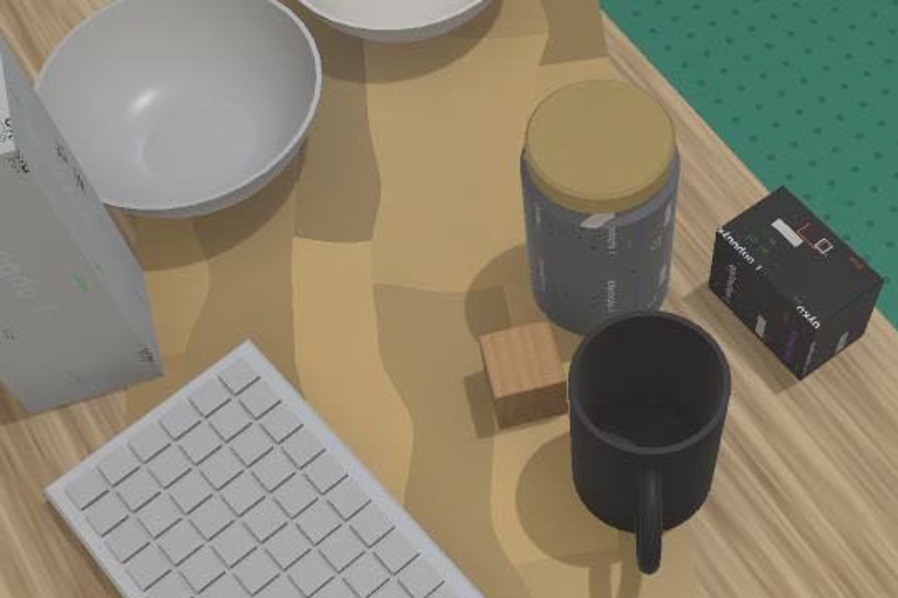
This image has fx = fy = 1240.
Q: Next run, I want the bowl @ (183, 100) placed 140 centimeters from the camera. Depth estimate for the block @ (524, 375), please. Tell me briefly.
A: The range from the camera to the block @ (524, 375) is 62.1 centimeters.
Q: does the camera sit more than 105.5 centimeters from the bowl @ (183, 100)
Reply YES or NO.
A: NO.
